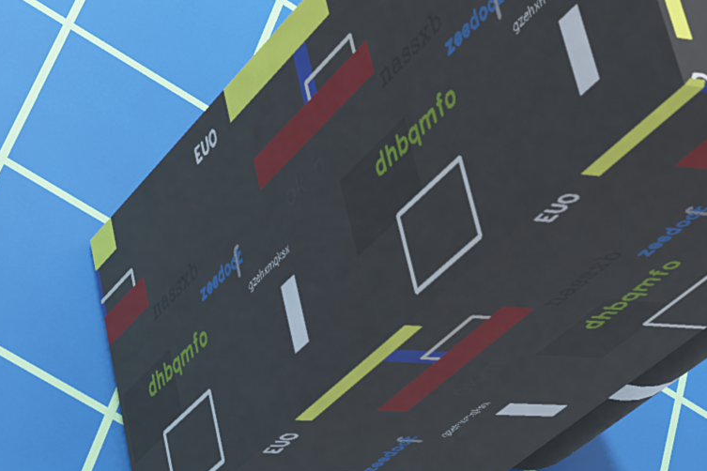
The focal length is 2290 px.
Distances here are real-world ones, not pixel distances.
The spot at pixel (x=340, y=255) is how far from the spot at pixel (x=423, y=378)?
2.8 cm
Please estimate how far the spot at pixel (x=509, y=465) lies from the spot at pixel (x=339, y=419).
5.8 cm
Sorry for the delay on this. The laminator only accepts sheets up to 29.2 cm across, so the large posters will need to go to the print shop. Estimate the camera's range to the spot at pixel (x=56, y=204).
51.4 cm
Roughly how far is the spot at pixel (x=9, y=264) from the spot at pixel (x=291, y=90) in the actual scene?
9.1 cm
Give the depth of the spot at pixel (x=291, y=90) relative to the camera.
44.3 cm
